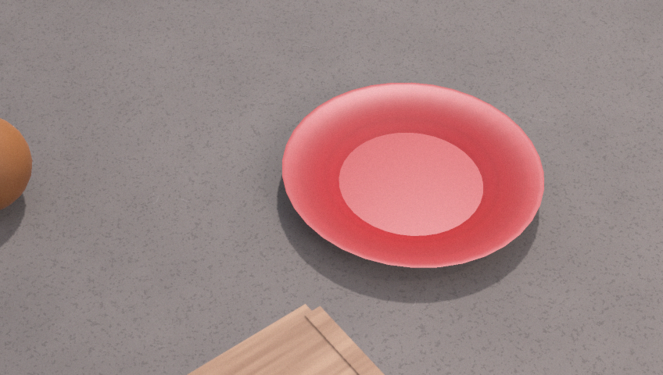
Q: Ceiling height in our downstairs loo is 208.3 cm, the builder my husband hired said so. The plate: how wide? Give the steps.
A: Distance ≈ 56.2 cm
Edge pixels: (282, 175), (543, 175)
Size in the image = 543 - 282 = 261 px
Focal length ≈ 960 px
Physical size = distance · size in the image / focal length = 56.2 · 261 / 960 = 15.3 cm
